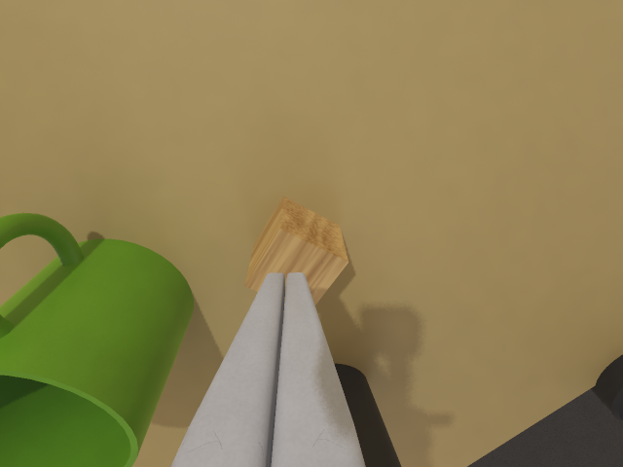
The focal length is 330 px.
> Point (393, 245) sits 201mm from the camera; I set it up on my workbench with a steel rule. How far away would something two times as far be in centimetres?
40.2
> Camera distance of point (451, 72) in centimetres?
15.4
